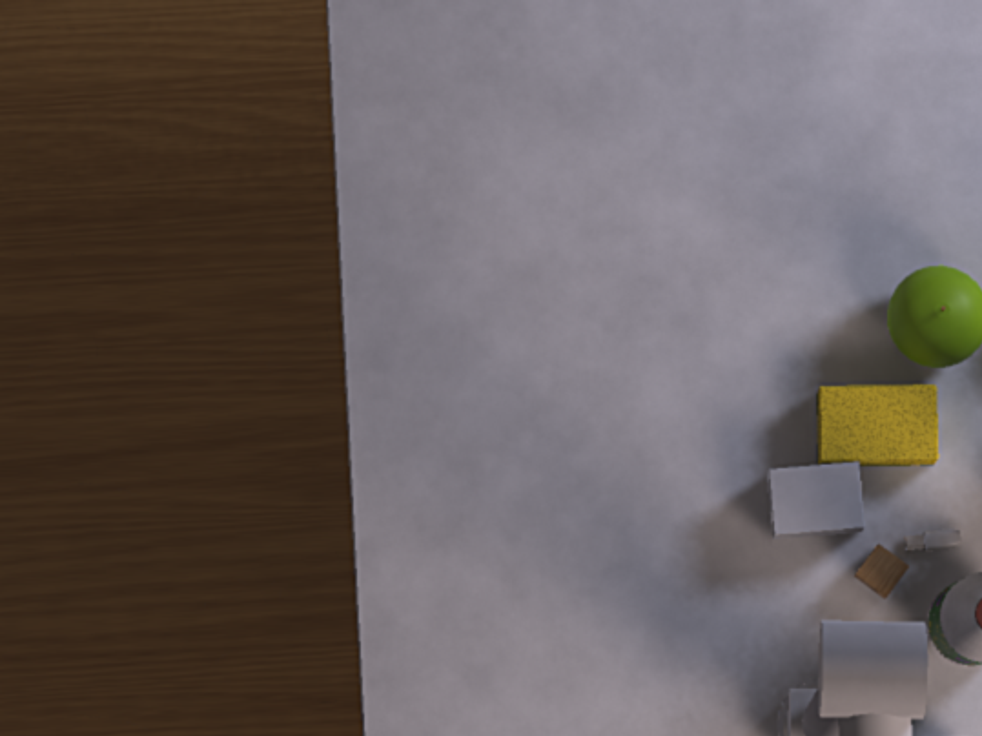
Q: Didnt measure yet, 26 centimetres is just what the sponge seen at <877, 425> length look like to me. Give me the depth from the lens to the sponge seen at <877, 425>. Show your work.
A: True size ≈ 9.6 cm
Opposite edges: (817, 425), (937, 425)
Apparent size = 937 − 817 = 120 px
Focal length ≈ 2800 px
Distance = focal length × true size ÷ apparent size = 2800 × 9.6 ÷ 120 = 224.0 cm
